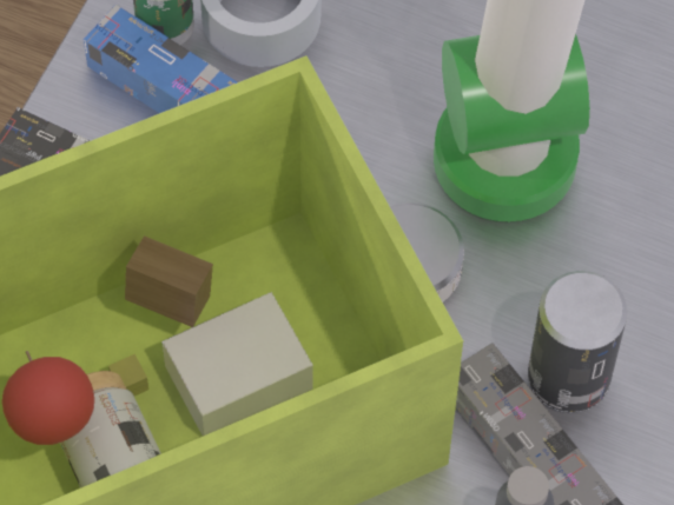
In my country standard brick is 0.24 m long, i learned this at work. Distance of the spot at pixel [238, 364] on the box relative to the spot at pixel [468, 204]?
0.25 m
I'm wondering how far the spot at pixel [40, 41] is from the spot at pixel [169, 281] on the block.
1.35 m
